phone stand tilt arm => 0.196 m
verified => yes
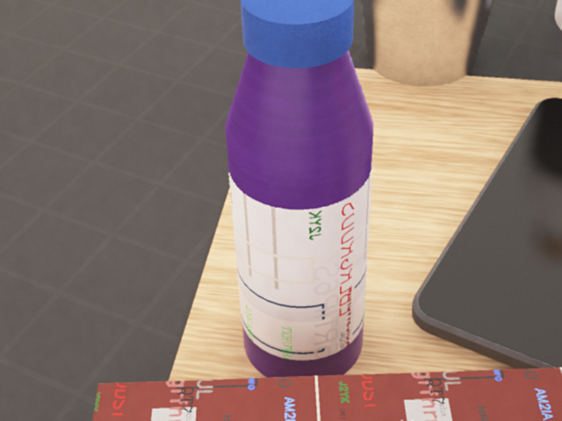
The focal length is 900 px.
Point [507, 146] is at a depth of 0.412 m.
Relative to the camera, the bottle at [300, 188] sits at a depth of 0.253 m.
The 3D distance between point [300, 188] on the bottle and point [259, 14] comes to 0.051 m.
